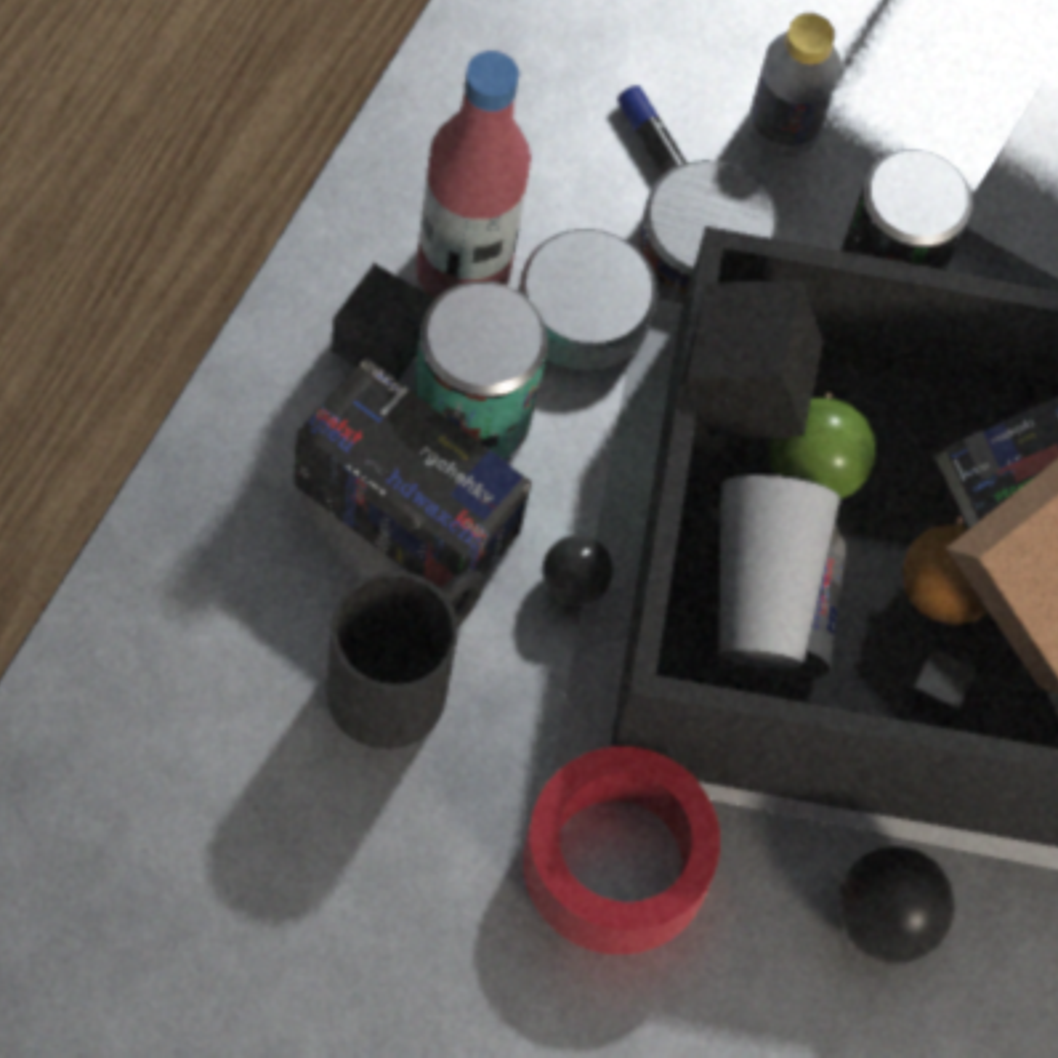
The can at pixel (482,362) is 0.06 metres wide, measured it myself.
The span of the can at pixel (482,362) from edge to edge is 0.06 metres.
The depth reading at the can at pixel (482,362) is 1.67 metres.
